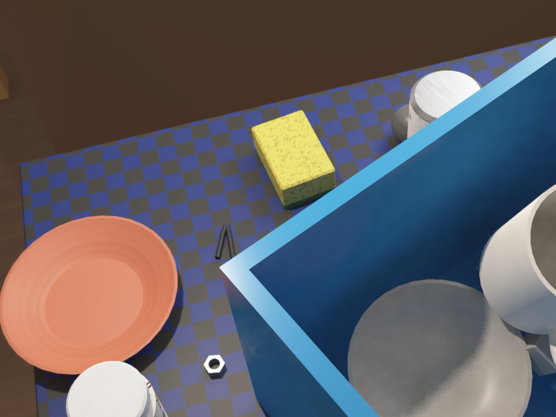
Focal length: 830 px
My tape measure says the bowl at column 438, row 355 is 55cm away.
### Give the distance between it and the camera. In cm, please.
55

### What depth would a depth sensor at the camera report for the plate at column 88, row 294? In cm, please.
67.1

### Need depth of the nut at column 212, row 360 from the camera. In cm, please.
62.8

